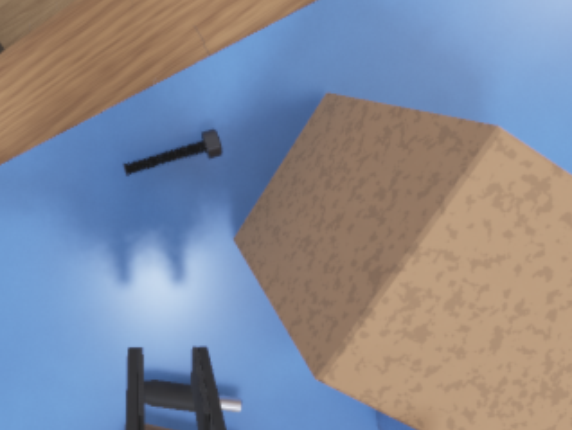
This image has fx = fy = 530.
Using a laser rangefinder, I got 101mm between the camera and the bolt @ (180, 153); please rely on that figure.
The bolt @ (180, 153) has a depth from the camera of 101mm.
